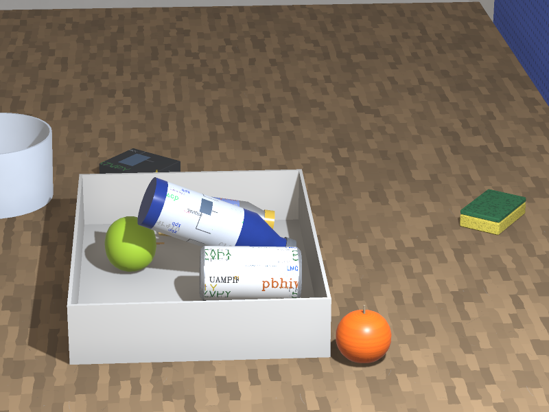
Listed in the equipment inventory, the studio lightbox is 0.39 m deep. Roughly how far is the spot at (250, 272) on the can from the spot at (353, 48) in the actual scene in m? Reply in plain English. Taking depth into account, the spot at (250, 272) on the can and the spot at (353, 48) are 1.08 m apart.
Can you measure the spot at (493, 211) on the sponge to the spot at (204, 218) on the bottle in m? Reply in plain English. In the real scene, the spot at (493, 211) on the sponge and the spot at (204, 218) on the bottle are separated by 0.44 m, point to point.
